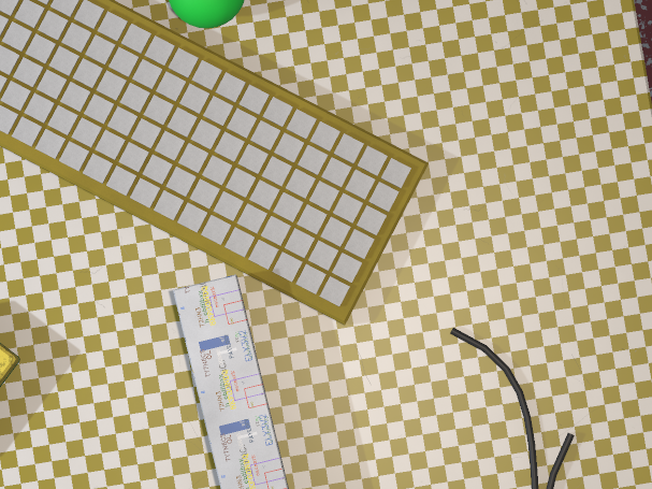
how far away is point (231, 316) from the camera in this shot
1.86 m
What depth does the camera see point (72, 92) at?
1.89 m
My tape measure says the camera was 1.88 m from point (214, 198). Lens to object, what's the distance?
1.88 m
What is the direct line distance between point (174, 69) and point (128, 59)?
0.03 m
